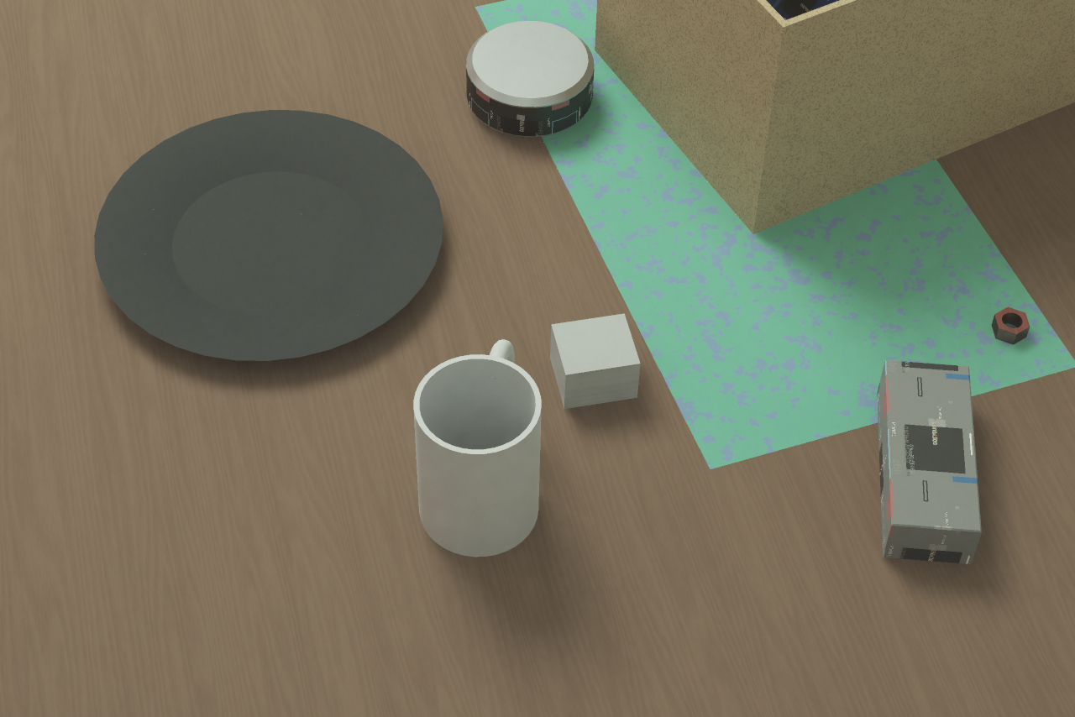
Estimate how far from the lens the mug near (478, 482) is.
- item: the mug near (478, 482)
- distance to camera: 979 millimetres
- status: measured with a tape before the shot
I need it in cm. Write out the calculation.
Depth ≈ 97.9 cm, as given
There's nothing to calculate: the depth is 97.9 cm.
